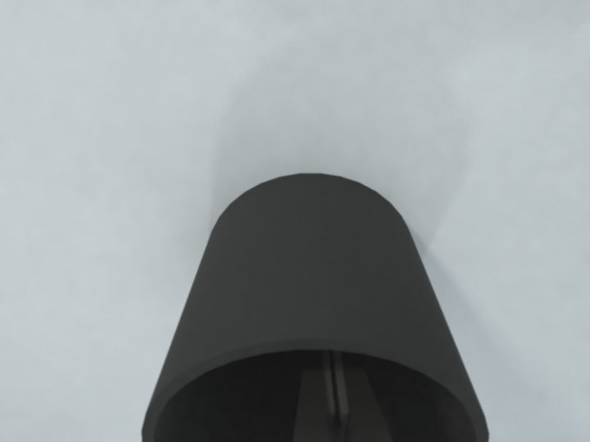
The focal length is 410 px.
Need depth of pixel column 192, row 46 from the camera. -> 12.7 centimetres
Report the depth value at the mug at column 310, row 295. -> 9.2 centimetres
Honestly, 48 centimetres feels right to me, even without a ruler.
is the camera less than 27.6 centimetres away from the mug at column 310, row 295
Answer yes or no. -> Yes
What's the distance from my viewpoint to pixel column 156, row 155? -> 14.7 centimetres
